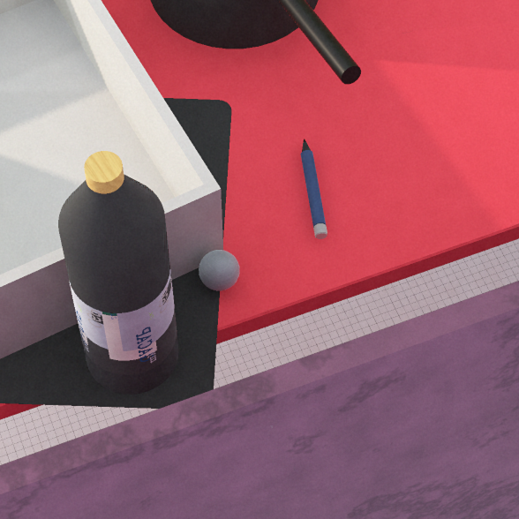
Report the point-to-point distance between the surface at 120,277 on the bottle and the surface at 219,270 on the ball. 0.22 m
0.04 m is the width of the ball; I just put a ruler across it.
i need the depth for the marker 1.6 m
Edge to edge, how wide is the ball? 0.04 m
